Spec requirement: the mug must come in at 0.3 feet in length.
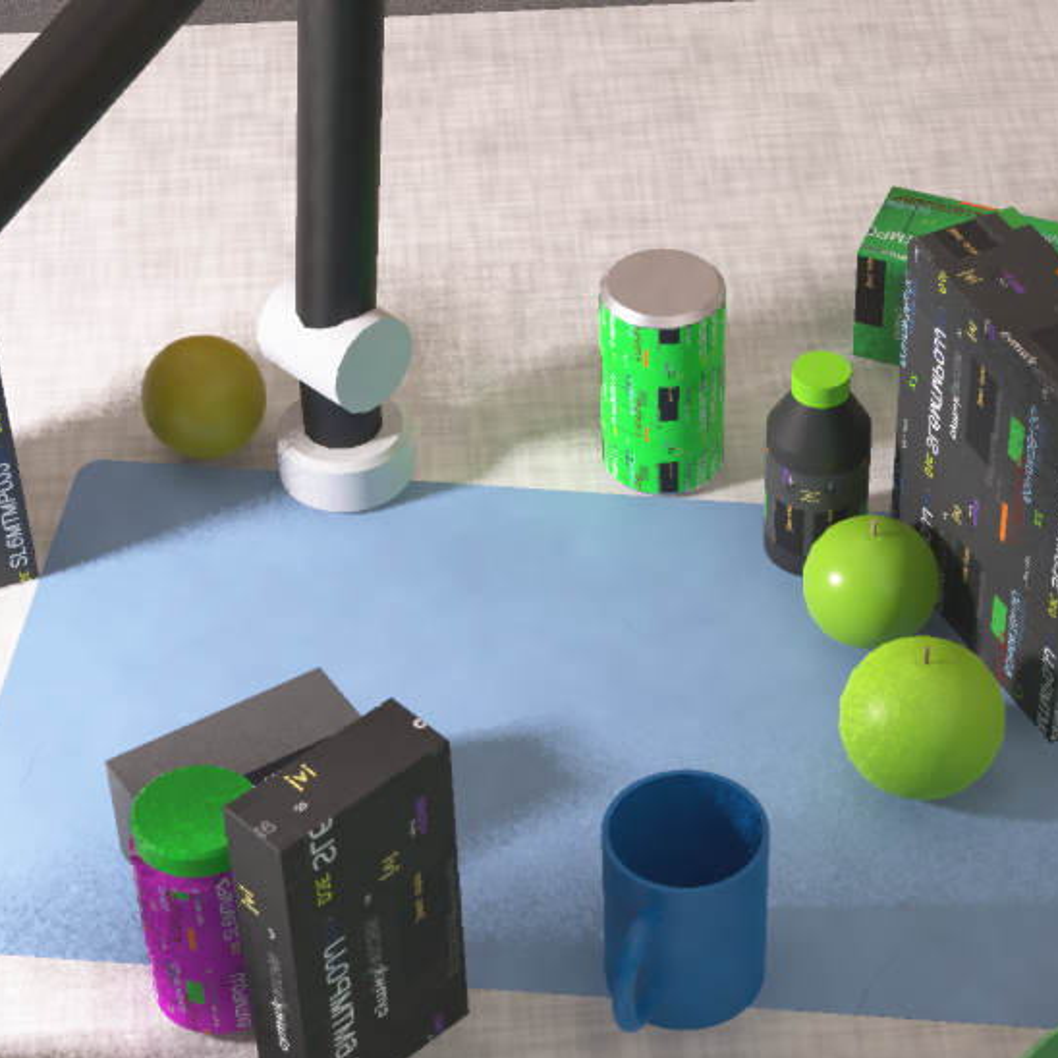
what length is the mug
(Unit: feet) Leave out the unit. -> 0.4
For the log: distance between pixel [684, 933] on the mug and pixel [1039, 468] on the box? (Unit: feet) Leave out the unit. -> 0.9
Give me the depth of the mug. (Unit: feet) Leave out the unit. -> 4.7
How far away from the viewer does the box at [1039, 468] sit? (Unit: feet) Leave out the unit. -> 5
